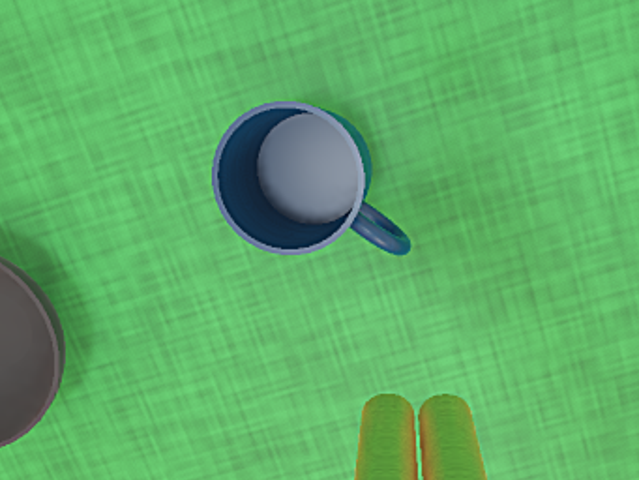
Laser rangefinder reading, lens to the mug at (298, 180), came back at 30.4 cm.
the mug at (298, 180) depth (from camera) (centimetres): 30.4
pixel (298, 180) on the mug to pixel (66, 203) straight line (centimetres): 12.2
